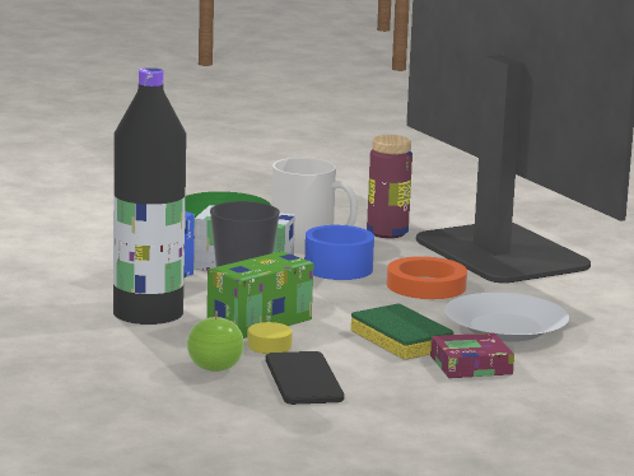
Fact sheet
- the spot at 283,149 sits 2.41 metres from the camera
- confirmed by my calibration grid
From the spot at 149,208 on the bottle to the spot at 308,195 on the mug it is 0.27 metres.
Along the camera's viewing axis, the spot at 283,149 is 2.41 metres out.
